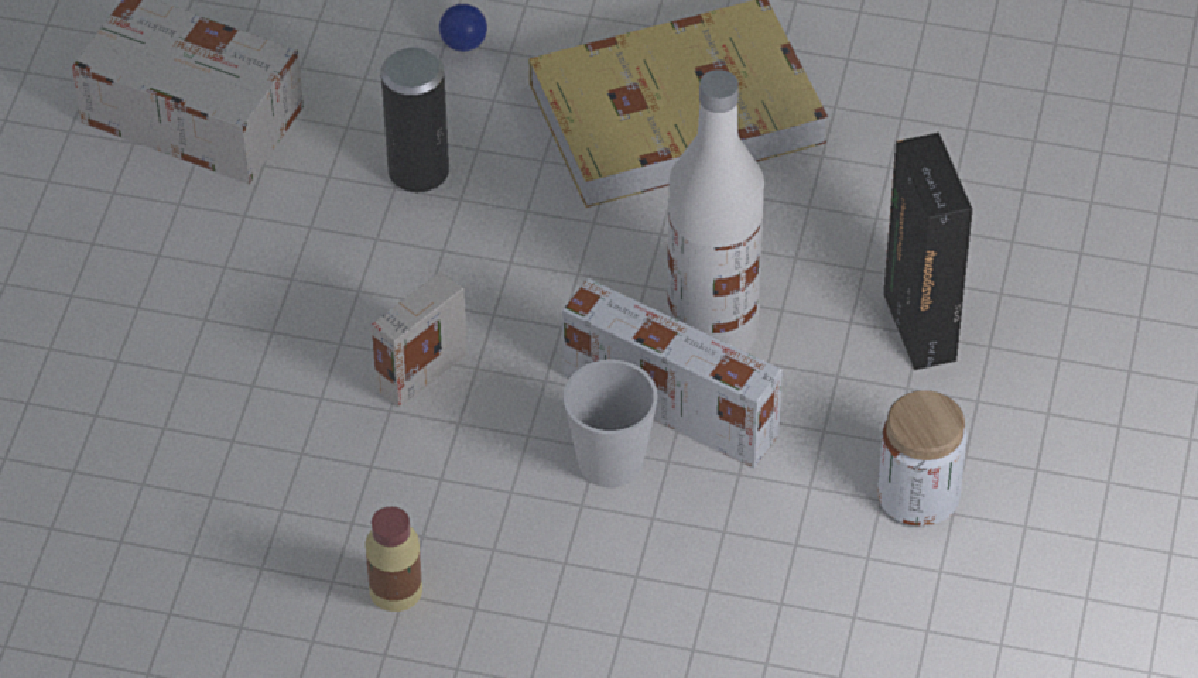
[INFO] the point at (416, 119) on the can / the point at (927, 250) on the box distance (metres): 0.46
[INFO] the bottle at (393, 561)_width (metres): 0.04
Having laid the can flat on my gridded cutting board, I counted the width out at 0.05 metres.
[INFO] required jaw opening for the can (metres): 0.05
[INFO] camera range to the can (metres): 3.23
